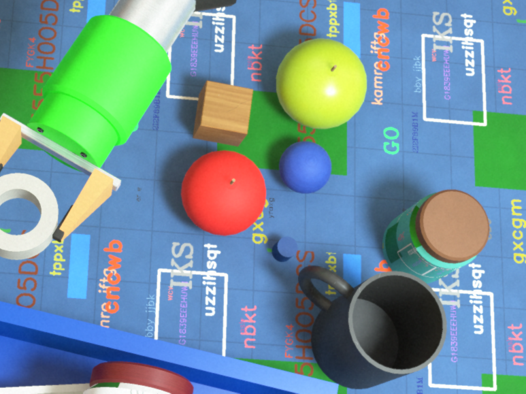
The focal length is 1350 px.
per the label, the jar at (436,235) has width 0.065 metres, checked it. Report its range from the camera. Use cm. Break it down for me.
True size ~ 6.5 cm (as stated)
Opposite edges: (417, 202), (454, 270)
Apparent size = sqrt((454 - 417)**2 + (270 - 202)**2) = 77 px
Depth = focal length * true size / apparent size = 1350 * 6.5 / 77 = 114.0 cm
